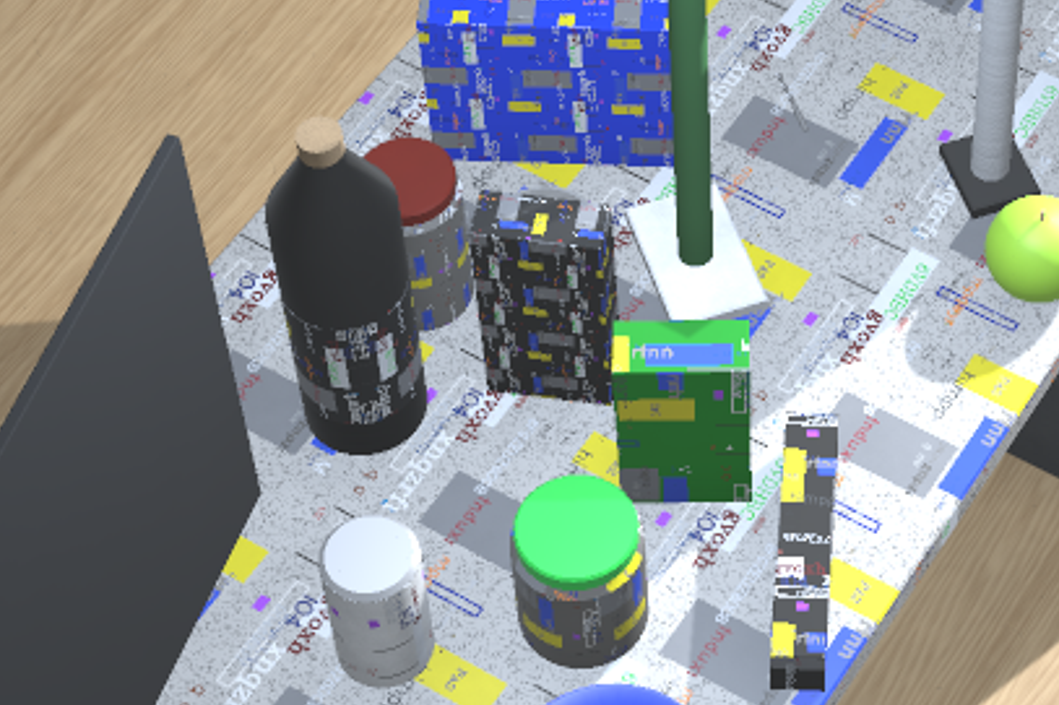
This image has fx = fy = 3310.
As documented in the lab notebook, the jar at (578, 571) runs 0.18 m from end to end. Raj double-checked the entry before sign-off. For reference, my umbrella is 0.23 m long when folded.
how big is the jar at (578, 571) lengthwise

Based on your figure, 0.18 m.

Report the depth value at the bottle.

2.97 m.

